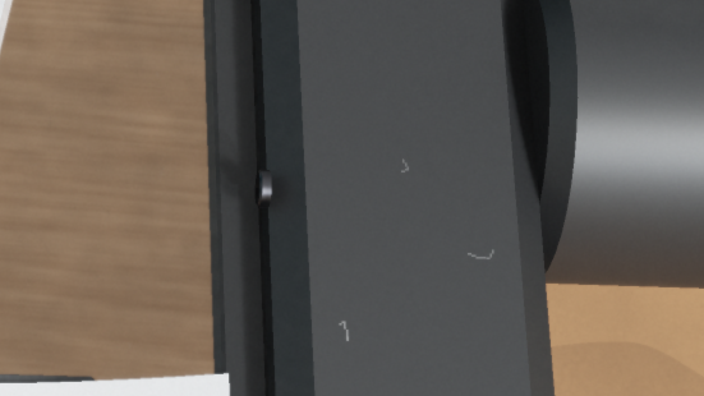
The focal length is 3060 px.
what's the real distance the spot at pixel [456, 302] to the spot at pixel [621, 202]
2.8cm.
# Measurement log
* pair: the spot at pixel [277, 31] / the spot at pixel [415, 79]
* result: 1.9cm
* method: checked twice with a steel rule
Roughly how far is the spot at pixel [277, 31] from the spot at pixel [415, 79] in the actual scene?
1.9cm.
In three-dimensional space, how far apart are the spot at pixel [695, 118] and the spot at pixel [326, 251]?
5.1cm.
